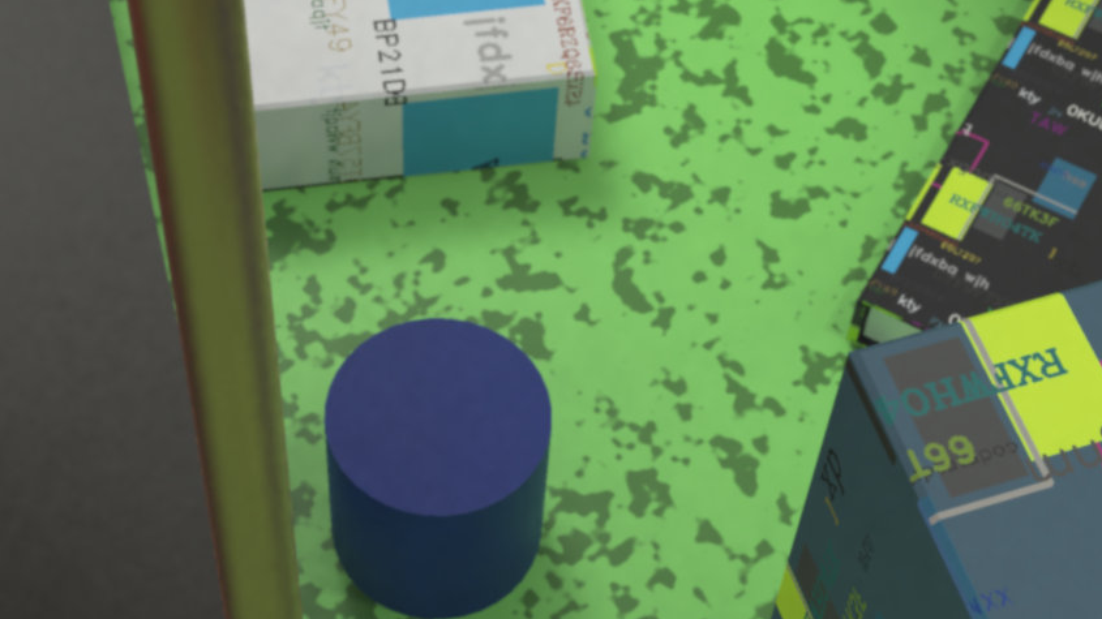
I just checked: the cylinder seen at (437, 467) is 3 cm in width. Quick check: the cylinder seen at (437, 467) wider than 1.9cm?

yes

